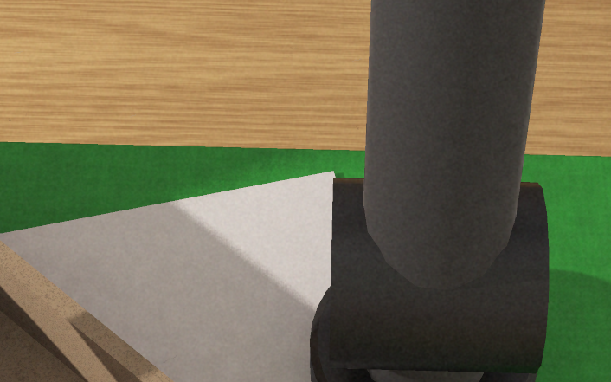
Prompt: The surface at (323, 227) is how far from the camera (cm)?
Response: Depth: 89.3 cm.

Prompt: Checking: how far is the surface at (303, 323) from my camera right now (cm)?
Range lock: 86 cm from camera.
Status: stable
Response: That's 86 cm.

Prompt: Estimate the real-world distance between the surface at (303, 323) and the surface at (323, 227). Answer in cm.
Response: Straight line: 6 cm.

